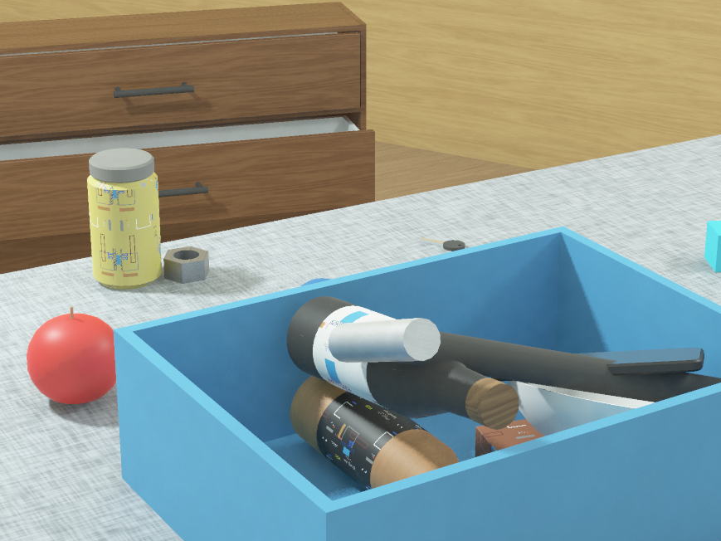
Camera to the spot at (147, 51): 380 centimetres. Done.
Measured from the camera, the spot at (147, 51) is 380 centimetres away.
